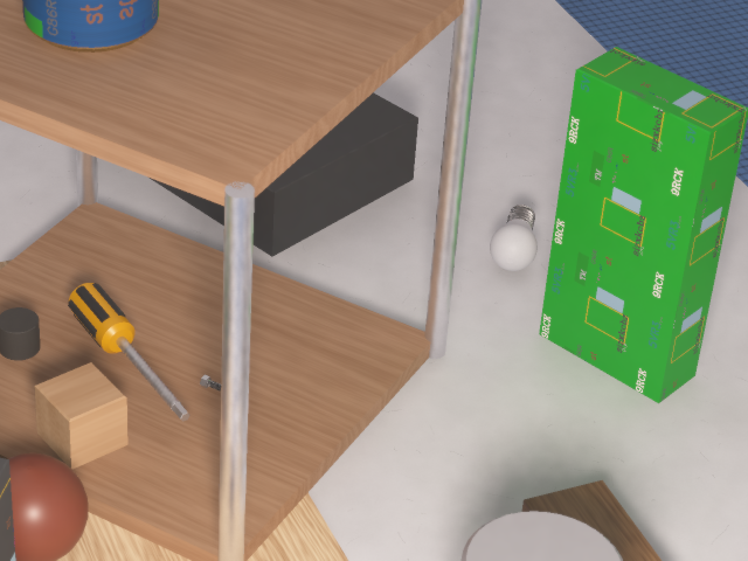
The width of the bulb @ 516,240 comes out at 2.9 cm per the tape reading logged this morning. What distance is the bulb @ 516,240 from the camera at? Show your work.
True size: about 2.9 cm (your figure)
Edge pixels: (492, 237), (534, 237)
Size in pixels = 534 - 492 = 42 px
Focal length: about 2020 px
Distance = focal length * true size / size in pixels = 2020 * 2.9 / 42 = 139.5 cm
